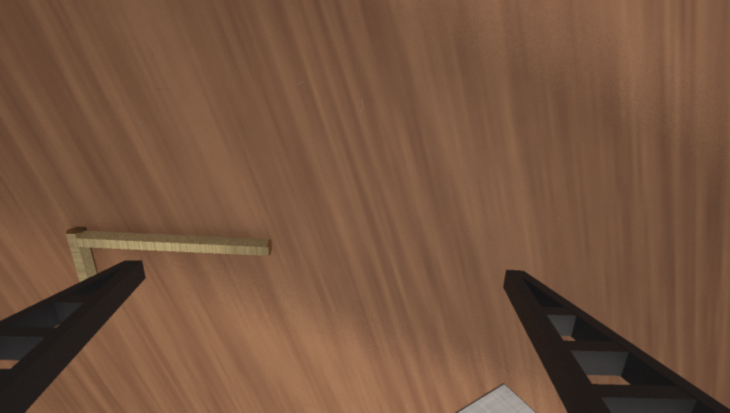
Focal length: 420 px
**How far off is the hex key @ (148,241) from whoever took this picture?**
approx. 6.5 inches

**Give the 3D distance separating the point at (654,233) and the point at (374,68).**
approx. 4.9 inches

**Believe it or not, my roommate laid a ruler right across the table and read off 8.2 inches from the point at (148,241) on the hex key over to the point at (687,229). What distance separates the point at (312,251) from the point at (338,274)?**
approx. 0.6 inches

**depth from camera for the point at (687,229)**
approx. 6.3 inches

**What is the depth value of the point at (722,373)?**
approx. 7.3 inches

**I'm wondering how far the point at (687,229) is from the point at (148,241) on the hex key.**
8.2 inches

